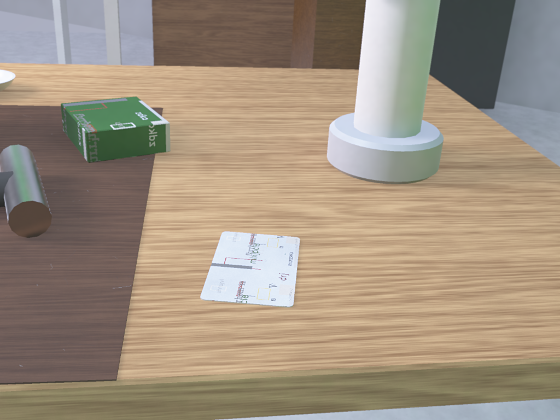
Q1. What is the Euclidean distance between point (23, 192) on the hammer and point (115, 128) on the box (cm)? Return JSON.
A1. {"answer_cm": 13.8}

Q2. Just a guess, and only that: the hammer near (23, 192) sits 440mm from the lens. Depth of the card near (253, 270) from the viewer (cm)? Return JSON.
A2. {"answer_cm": 40.3}

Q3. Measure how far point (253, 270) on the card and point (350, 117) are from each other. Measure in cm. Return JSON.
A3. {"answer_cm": 23.8}

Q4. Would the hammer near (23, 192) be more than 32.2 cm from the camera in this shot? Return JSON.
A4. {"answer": true}

